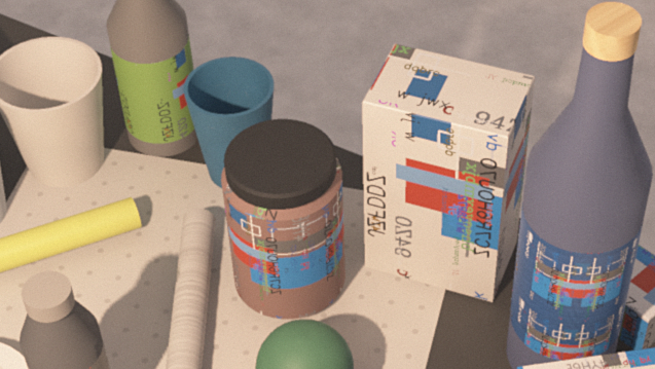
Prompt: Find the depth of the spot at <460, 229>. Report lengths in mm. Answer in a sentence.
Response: I'd say 934mm.

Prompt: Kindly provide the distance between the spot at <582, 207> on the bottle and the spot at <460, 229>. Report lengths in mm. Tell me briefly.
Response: Estimated: 162mm.

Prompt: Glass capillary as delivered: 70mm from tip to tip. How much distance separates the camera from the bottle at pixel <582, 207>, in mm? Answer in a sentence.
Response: The depth is 783mm.

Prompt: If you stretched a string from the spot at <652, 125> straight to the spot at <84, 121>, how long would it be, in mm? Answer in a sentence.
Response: I'd say 1553mm.

